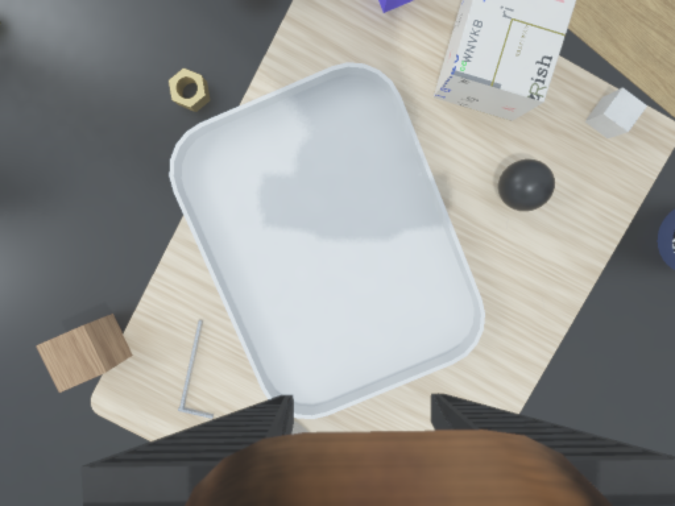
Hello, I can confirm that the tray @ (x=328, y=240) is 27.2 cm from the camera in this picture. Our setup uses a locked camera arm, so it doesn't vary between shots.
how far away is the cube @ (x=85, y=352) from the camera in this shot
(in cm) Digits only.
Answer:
24.6
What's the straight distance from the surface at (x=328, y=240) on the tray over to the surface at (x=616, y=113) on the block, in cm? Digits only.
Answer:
19.9
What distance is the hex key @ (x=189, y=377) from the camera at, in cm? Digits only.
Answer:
27.7
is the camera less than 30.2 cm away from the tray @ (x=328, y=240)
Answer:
Yes.
